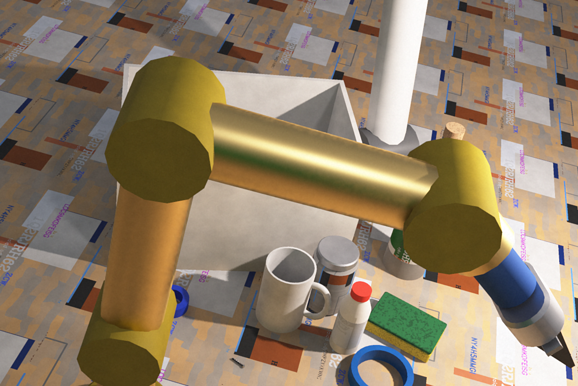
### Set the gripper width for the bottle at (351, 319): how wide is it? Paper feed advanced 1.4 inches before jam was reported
Somewhere near 1.7 inches.

